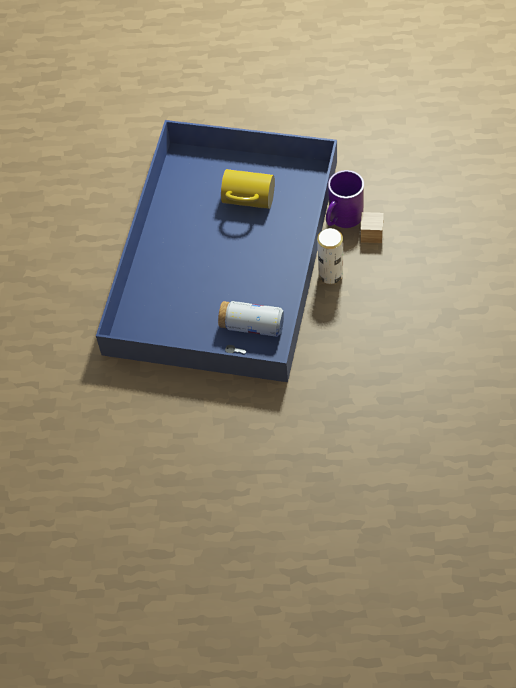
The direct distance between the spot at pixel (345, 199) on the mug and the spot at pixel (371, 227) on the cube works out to 0.08 metres.
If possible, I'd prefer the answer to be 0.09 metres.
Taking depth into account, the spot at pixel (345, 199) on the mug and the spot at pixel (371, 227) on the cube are 0.08 metres apart.
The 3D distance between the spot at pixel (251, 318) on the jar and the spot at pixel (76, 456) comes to 0.46 metres.
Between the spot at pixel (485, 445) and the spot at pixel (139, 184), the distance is 1.01 metres.
